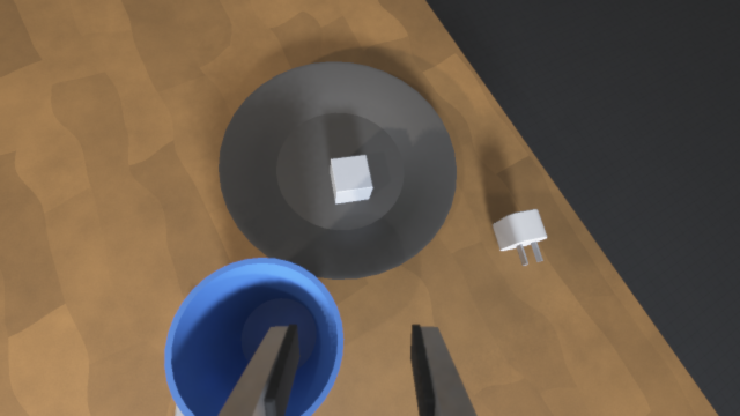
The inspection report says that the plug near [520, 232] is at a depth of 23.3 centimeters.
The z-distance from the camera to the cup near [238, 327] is 21.5 centimeters.
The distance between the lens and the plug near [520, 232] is 23.3 centimeters.
